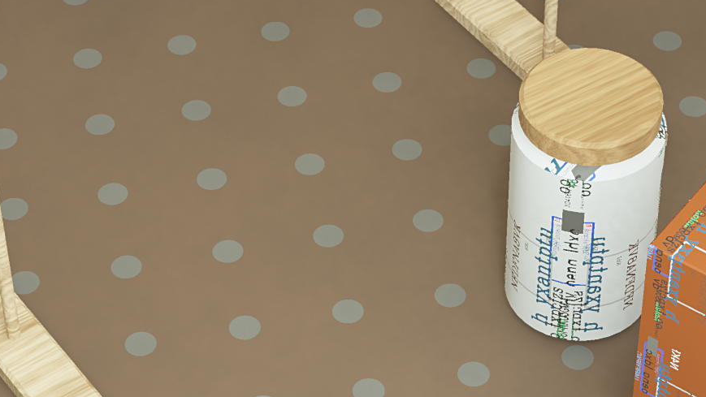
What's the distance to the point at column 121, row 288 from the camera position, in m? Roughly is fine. About 1.31 m.
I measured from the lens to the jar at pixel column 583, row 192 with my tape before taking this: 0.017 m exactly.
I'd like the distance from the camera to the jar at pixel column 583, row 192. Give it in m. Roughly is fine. It looks closer to 1.2 m, so I'd double-check that 0.017 m.
